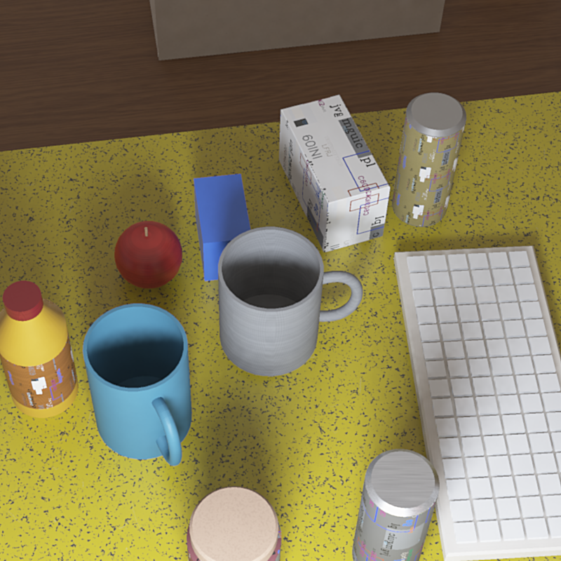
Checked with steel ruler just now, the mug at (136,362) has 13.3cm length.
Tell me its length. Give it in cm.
13.3 centimeters end to end.
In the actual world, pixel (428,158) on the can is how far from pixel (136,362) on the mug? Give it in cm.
I get 31.4 centimeters.
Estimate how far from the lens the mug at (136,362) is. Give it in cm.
The camera is 105.7 centimeters from the mug at (136,362).
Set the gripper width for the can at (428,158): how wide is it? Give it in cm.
5.1 centimeters wide.
